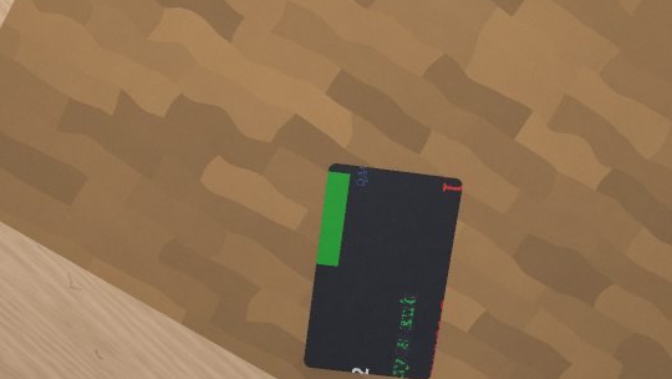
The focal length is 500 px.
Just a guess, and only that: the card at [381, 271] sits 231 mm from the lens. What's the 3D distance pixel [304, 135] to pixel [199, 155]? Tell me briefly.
I get 42 mm.

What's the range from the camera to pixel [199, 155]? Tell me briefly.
It's about 197 mm away.

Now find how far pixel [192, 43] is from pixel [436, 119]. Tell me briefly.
Roughly 99 mm in a straight line.

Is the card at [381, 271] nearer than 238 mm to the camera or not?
yes

